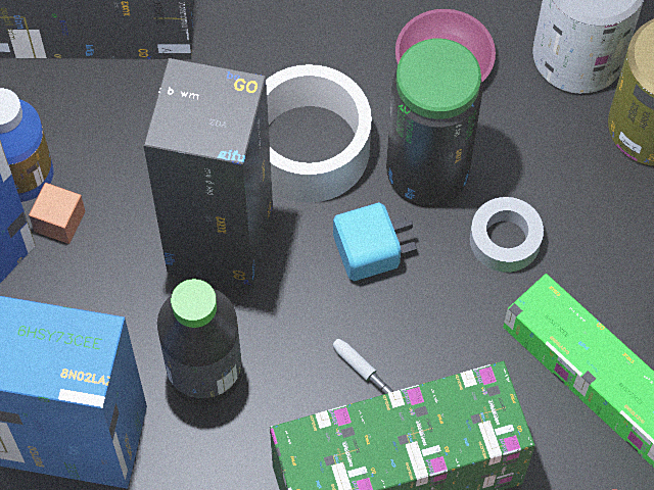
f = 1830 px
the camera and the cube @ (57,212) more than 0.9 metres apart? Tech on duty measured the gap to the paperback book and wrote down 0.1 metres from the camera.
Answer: yes
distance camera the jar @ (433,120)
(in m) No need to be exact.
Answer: 1.3
